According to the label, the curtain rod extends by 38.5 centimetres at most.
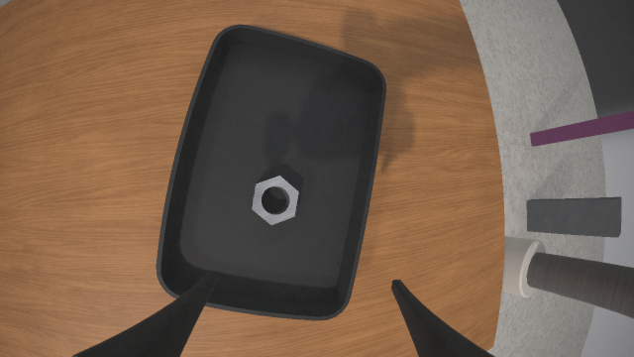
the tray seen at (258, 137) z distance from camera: 20.5 centimetres
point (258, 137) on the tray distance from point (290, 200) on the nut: 5.8 centimetres
